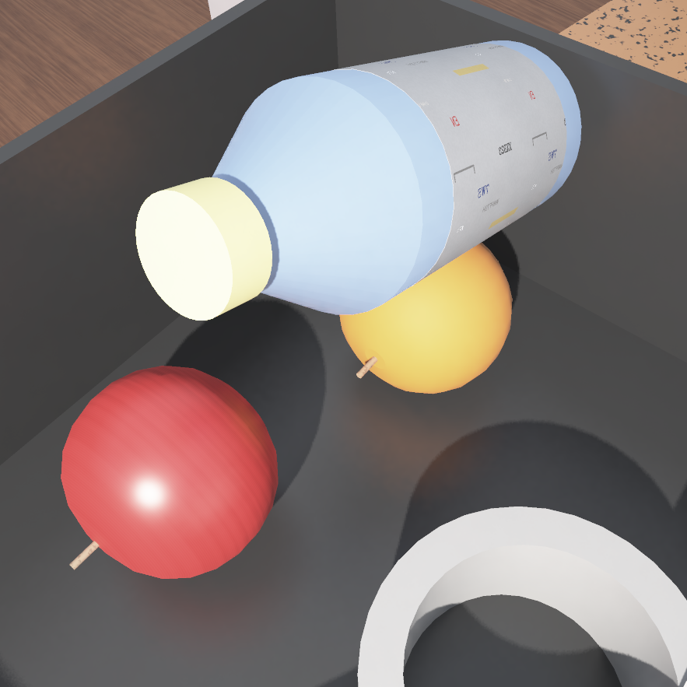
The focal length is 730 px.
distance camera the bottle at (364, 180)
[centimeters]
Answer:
Roughly 17.5 centimeters.
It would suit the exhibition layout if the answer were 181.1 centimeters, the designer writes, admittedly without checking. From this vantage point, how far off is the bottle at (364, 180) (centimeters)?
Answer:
Roughly 17.5 centimeters.
